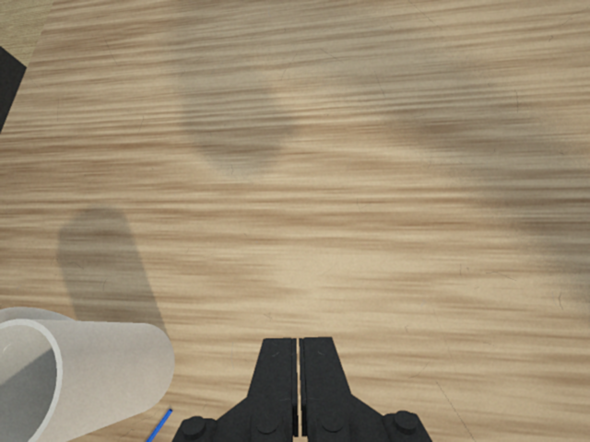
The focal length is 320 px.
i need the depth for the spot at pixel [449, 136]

0.279 m or so.

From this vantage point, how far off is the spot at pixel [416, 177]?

0.272 m, roughly.

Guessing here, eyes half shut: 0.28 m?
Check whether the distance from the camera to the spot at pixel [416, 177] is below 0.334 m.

yep

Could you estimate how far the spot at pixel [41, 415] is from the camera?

Looks like 0.202 m.

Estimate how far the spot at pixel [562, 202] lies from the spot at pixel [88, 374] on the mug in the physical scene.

0.34 m or so.

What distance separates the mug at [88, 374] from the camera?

About 0.174 m.

